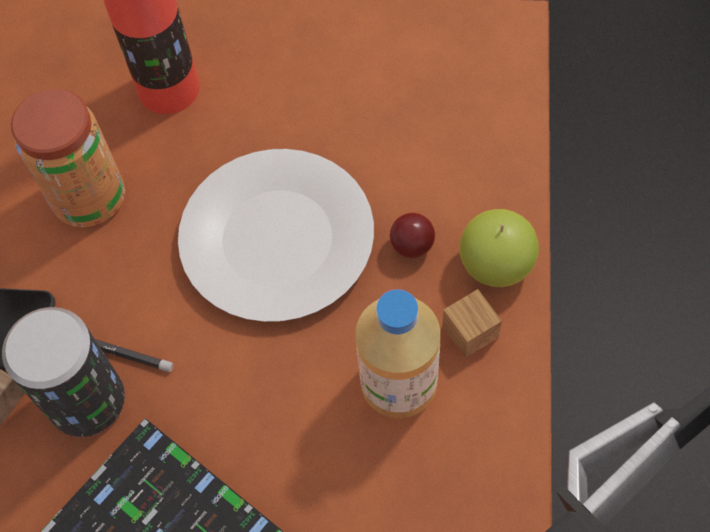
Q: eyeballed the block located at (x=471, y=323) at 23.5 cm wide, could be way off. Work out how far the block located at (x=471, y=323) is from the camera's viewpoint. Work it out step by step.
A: True size ≈ 4.3 cm
Edge pixels: (450, 337), (492, 309)
Size in the image = √((492 − 450)² + (337 − 309)²) = 50 px
Focal length ≈ 1090 px
Depth = focal length × true size / size in the image = 1090 × 4.3 / 50 = 93.7 cm
